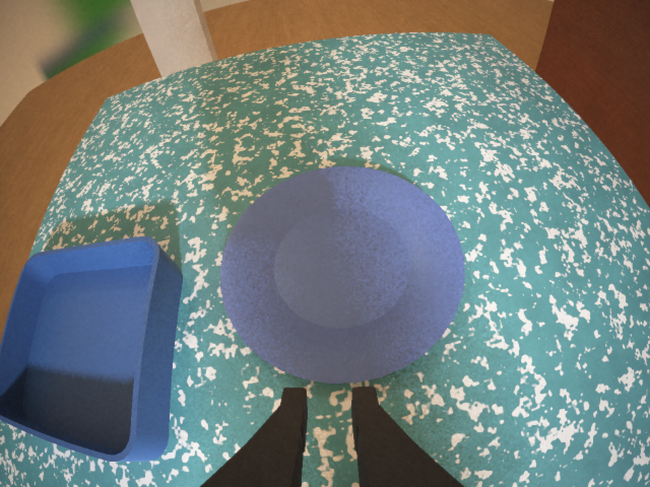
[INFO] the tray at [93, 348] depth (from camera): 0.21 m
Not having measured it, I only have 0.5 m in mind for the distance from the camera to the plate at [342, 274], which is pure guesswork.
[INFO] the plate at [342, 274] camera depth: 0.228 m
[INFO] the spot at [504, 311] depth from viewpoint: 0.203 m
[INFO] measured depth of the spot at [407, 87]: 0.359 m
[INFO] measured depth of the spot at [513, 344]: 0.189 m
